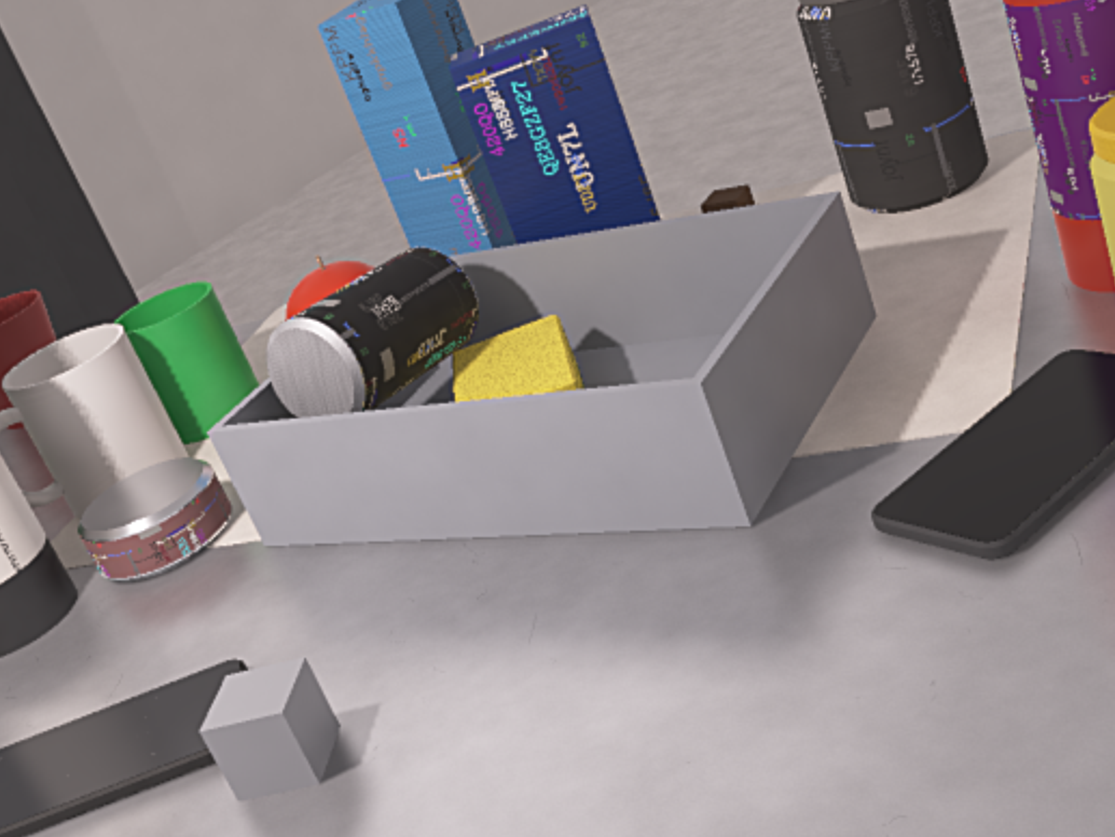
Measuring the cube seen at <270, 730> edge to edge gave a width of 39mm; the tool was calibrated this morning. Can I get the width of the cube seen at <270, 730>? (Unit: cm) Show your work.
Real span ≈ 3.9 cm, as given
Answer: 3.9 cm
